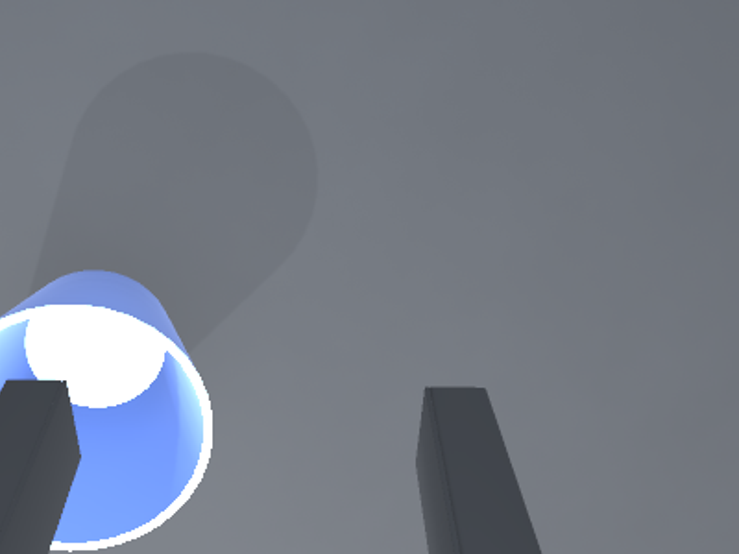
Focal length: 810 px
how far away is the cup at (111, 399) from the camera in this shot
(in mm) Roughly 331 millimetres from the viewpoint.
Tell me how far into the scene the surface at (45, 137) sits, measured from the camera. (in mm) Estimated at 299 millimetres.
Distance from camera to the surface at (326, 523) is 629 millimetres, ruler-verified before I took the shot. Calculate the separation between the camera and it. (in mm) The camera is 629 millimetres from the surface at (326, 523).
